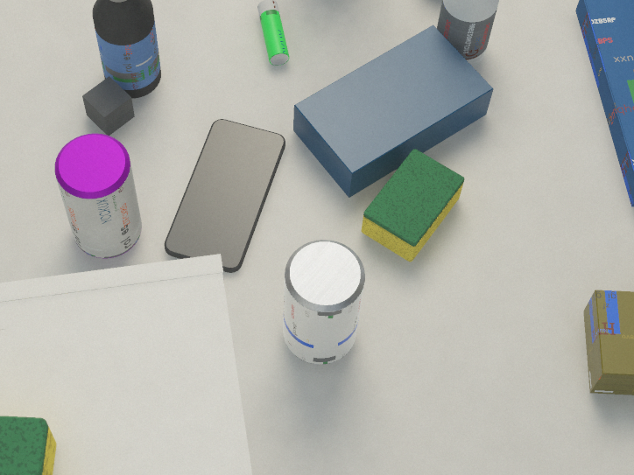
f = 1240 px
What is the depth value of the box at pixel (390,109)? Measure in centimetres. I'd say 118.3cm.
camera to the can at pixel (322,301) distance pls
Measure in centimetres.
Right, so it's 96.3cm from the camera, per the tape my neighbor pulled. The stated value is 96.3cm.
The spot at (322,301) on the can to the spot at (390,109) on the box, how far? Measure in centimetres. Straight line: 24.8cm.
